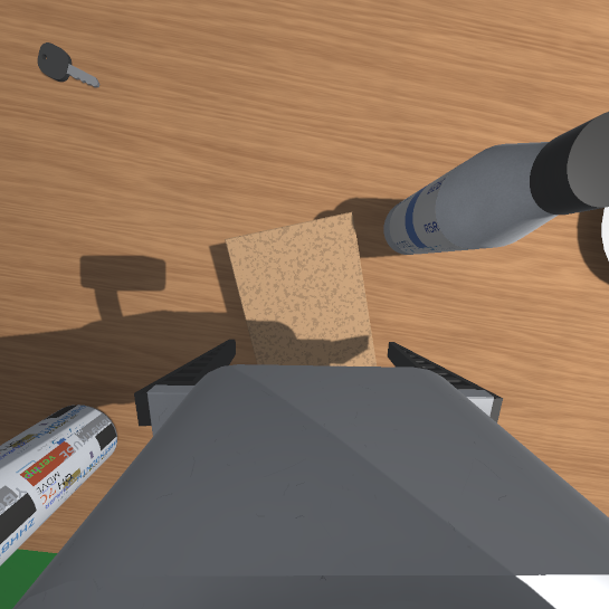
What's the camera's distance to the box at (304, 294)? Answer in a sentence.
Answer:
The distance between the lens and the box at (304, 294) is 0.18 m.
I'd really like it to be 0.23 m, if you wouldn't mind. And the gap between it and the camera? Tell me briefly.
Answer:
The depth of the box at (304, 294) is 0.18 m.
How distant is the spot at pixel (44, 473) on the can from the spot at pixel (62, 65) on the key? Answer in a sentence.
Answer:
From the spot at pixel (62, 65) on the key to the spot at pixel (44, 473) on the can it is 0.337 m.
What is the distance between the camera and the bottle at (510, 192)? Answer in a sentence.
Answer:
Measured from the camera, the bottle at (510, 192) is 0.099 m away.
